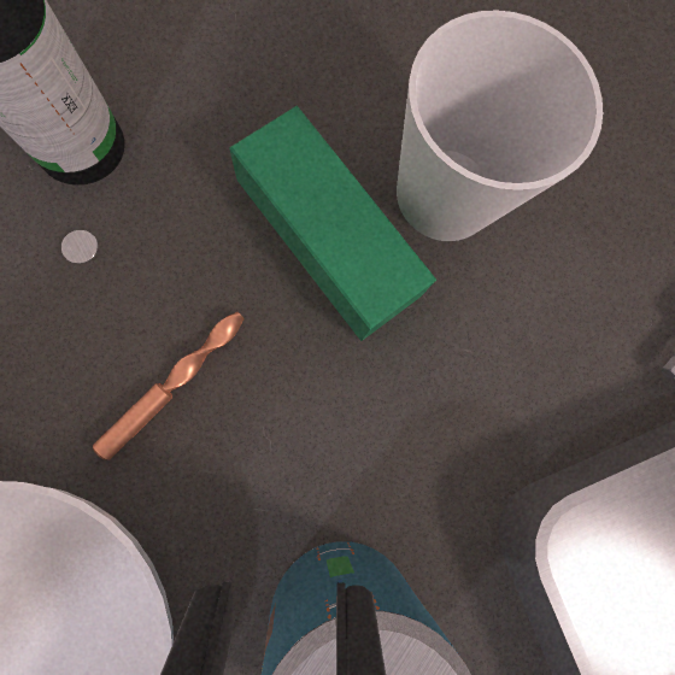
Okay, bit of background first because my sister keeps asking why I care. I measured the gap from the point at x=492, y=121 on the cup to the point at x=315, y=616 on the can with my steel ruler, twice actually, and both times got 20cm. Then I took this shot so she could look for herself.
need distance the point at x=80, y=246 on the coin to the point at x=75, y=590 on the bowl 13.9cm
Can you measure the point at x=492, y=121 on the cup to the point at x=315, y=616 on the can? 20cm
